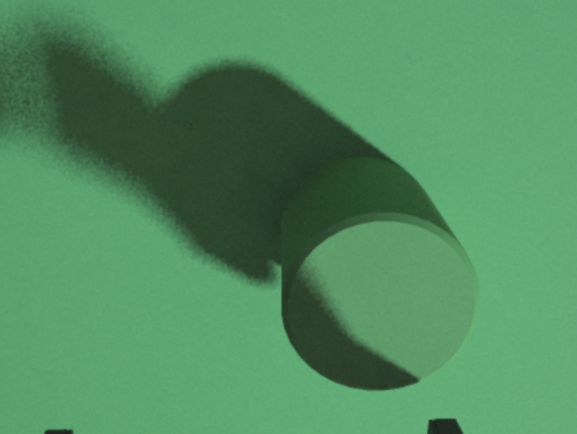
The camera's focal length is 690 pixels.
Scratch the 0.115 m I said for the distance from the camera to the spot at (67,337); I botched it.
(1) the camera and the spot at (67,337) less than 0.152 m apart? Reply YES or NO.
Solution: NO
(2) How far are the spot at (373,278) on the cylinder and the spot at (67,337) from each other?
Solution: 0.104 m
